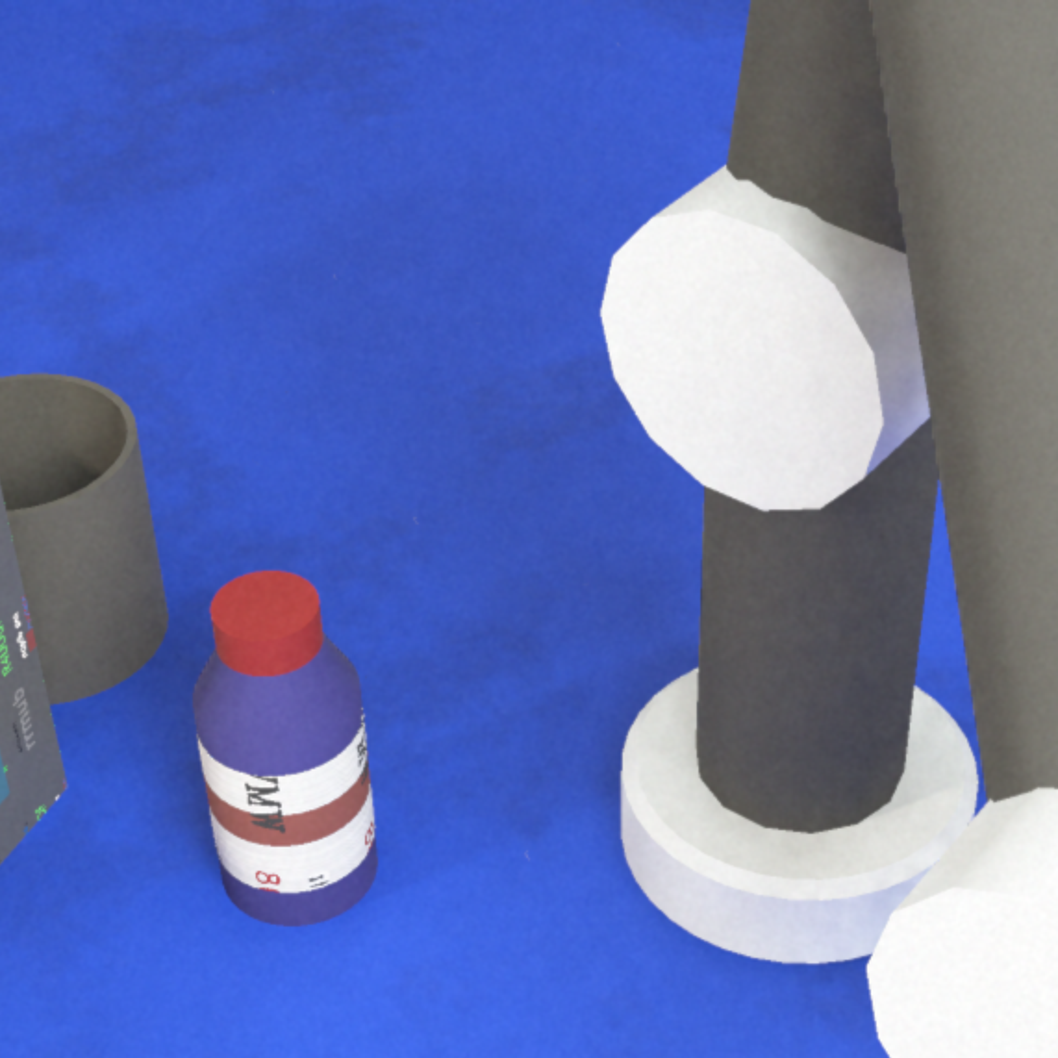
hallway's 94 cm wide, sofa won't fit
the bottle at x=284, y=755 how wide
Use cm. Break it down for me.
Depth ~ 63.1 cm
Edges: (200, 757), (366, 739)
Size in pixels = sqrt((366 - 200)**2 + (757 - 739)**2) = 167 px
Focal length ~ 2220 px
True size = depth * size in pixels / focal length = 63.1 * 167 / 2220 = 4.7 cm
